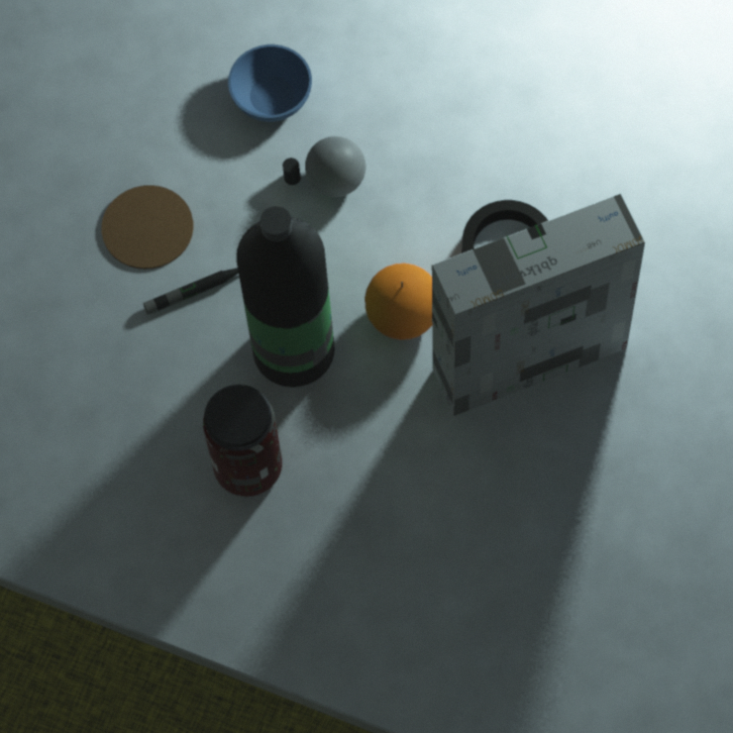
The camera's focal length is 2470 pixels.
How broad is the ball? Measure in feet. approximately 0.2 feet
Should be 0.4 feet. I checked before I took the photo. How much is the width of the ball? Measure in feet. 0.4 feet
